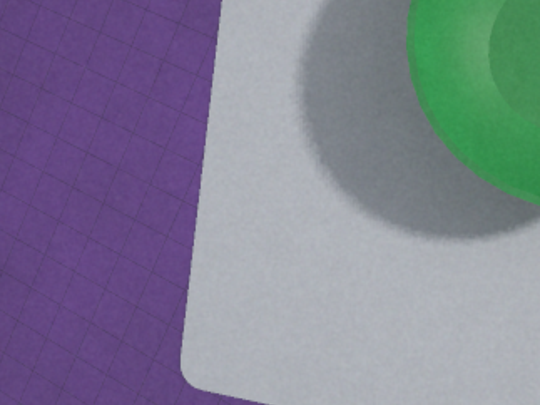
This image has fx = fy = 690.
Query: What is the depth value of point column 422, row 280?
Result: 11.9 inches
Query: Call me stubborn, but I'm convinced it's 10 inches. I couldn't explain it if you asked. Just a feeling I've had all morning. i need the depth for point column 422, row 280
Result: 11.9 inches
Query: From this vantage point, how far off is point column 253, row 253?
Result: 12.7 inches
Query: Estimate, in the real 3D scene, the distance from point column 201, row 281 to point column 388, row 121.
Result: 4.5 inches
